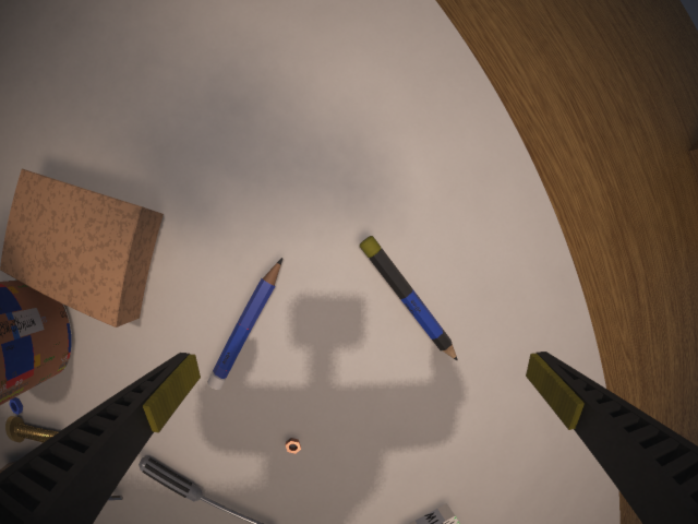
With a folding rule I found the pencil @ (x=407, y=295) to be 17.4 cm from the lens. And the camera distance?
17.4 cm
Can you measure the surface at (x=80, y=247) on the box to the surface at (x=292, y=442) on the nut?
about 15.5 cm
